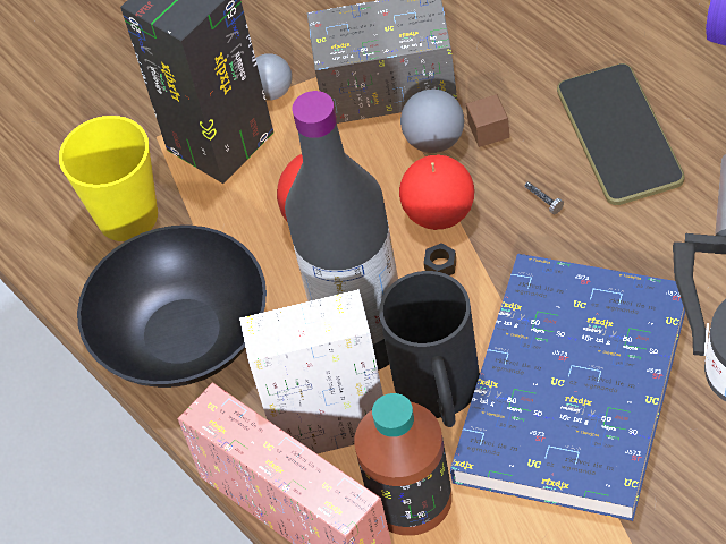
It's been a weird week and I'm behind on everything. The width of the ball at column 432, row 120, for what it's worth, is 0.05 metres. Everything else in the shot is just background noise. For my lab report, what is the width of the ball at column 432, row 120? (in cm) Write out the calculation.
True size ≈ 5.0 cm (given)
So the width is 5.0 cm.
